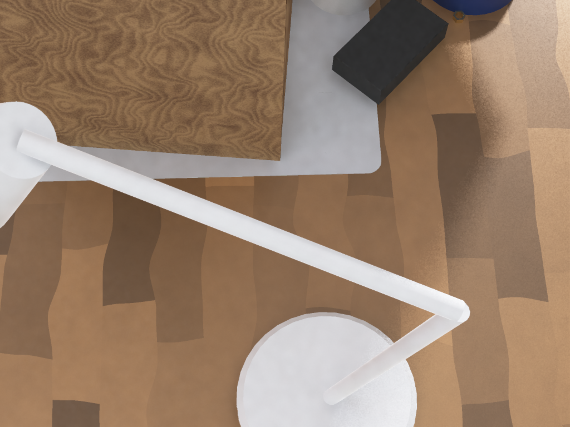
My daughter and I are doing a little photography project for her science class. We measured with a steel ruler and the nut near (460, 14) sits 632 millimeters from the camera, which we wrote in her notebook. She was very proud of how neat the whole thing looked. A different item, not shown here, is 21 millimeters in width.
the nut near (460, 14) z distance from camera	632 millimeters
